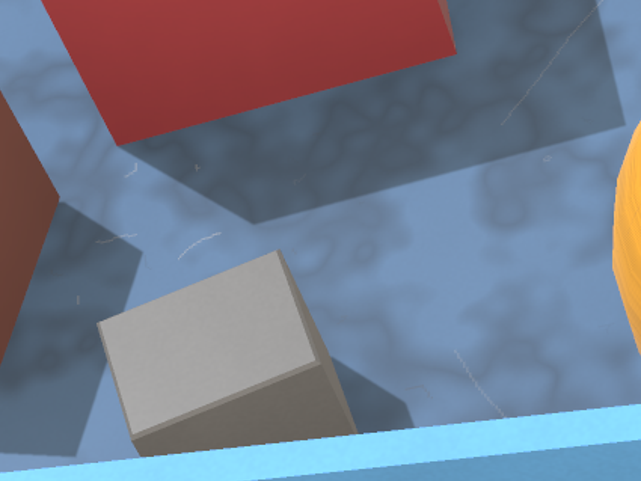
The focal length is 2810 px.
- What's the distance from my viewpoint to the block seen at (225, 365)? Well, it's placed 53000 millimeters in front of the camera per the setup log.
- I think there's been a mix-up: it looks like 387 millimeters, not 53000 millimeters.
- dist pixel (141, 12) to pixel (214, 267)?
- I get 41 millimeters.
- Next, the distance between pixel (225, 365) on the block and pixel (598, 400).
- They're about 54 millimeters apart.
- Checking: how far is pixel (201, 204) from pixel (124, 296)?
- Just about 20 millimeters.
